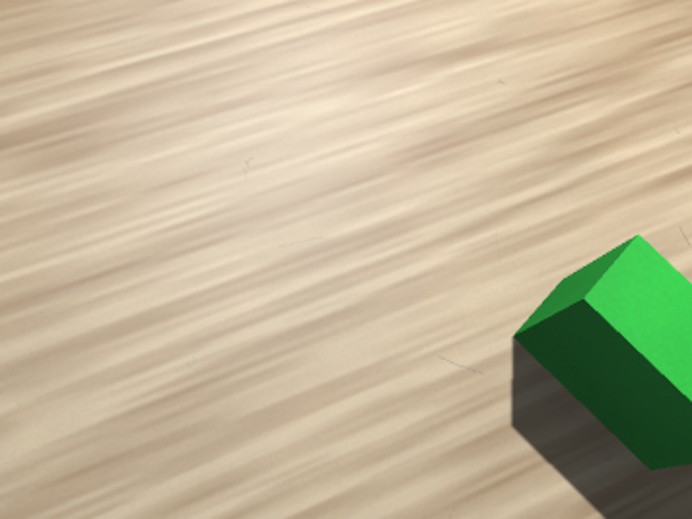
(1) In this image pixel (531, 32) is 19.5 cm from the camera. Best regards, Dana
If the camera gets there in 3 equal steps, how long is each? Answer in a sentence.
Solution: Going by the figure you gave, it's 6.5 cm.
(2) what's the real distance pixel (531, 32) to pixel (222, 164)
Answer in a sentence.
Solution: It comes to 7.8 cm.
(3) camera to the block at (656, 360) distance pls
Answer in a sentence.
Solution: The depth is 14.6 cm.
